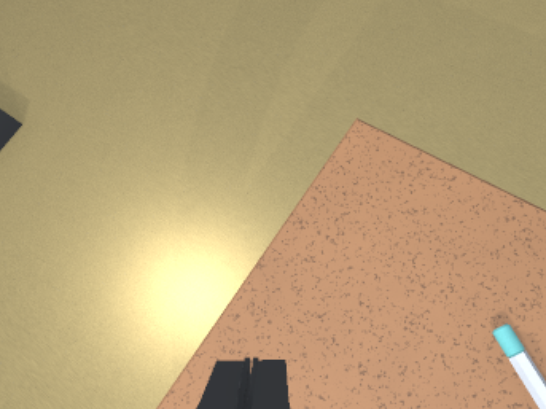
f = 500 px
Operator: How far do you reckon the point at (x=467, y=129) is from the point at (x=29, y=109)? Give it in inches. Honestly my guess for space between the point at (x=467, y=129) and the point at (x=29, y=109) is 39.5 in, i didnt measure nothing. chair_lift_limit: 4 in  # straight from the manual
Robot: 41.7
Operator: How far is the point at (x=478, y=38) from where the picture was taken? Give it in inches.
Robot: 41.5
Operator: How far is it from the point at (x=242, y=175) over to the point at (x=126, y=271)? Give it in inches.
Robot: 12.5
